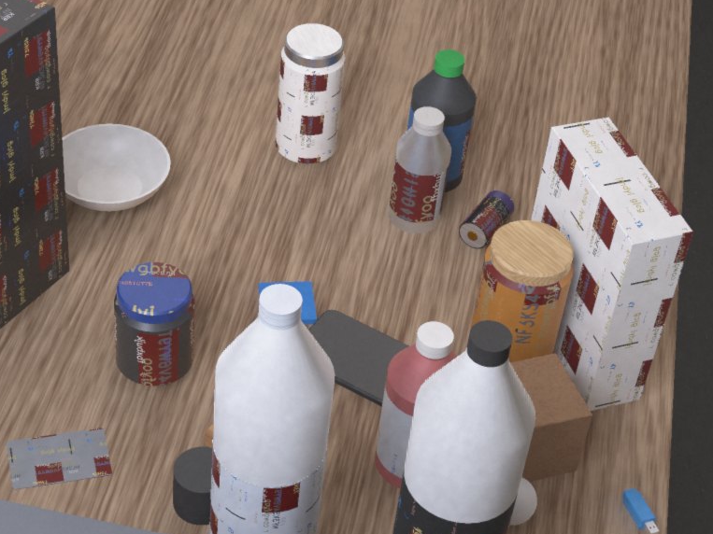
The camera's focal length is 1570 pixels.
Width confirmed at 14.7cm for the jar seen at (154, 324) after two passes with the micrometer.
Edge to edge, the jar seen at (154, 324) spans 14.7cm.
